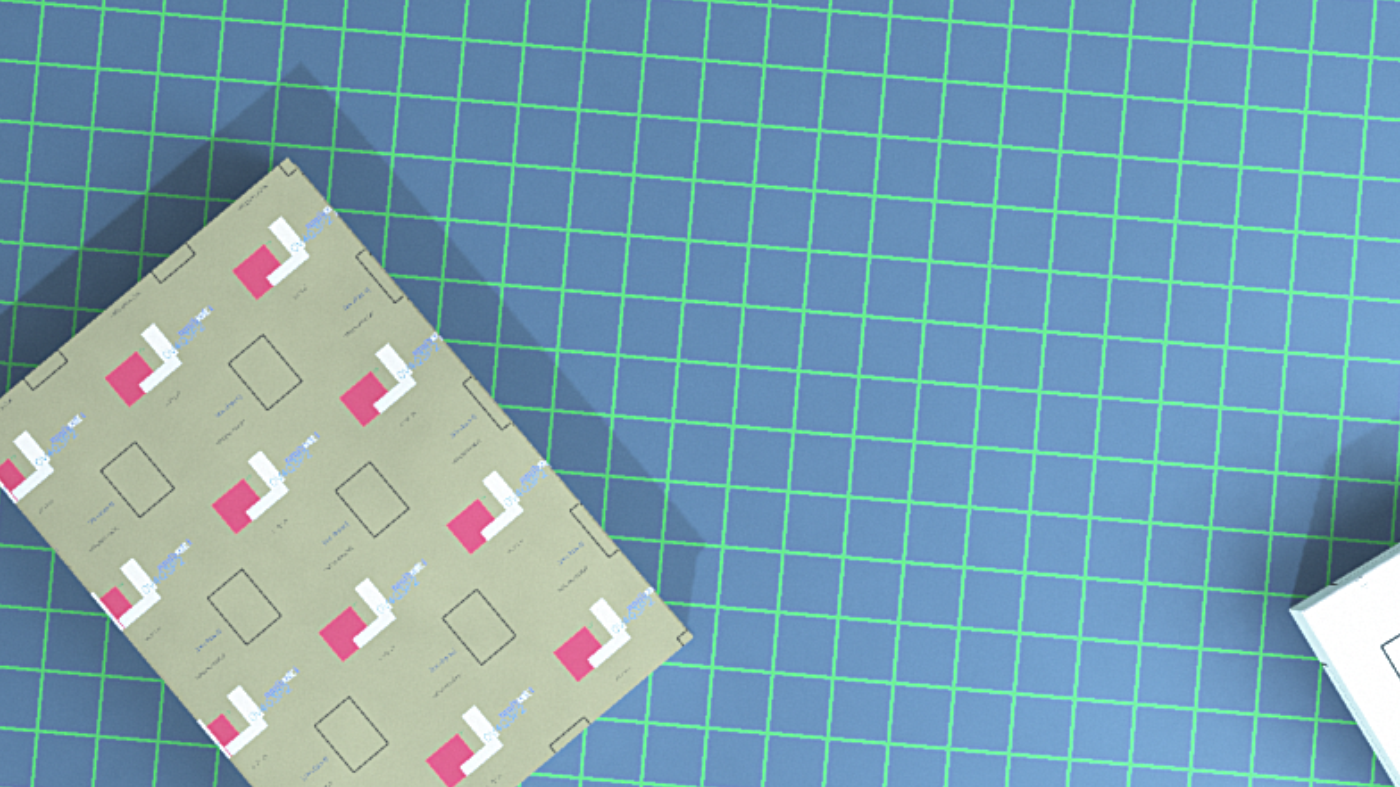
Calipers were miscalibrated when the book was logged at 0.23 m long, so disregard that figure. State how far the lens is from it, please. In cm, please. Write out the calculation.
True span ≈ 20.3 cm
Edges: (124, 296), (526, 775)
Apparent span = √((526 − 124)² + (775 − 296)²) = 625 px
Focal length ≈ 5220 px
Depth = focal length × true span / apparent span = 5220 × 20.3 / 625 = 169.5 cm
